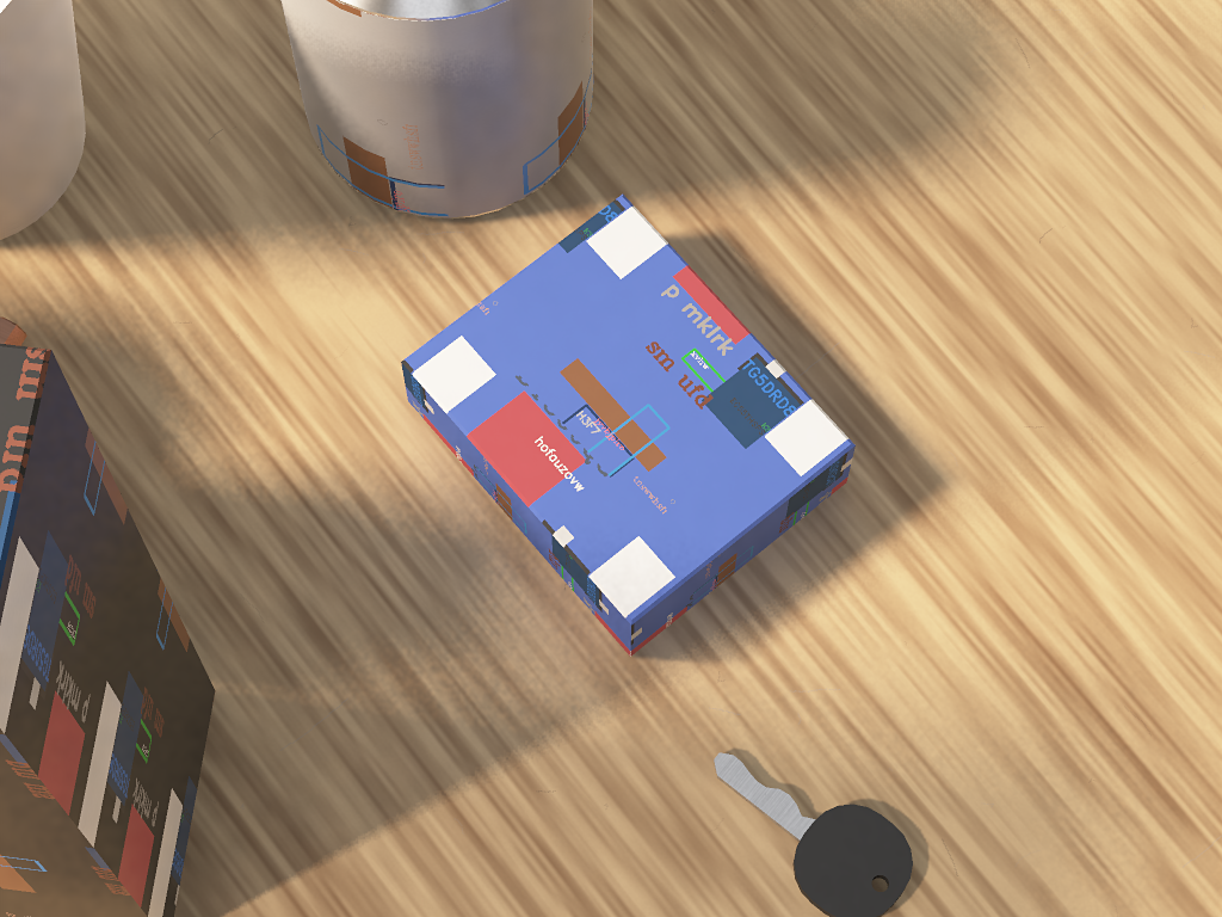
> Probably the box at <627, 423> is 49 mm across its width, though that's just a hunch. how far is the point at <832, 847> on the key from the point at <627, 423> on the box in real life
Roughly 110 mm
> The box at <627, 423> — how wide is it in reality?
Roughly 89 mm
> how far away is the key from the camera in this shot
Roughly 652 mm
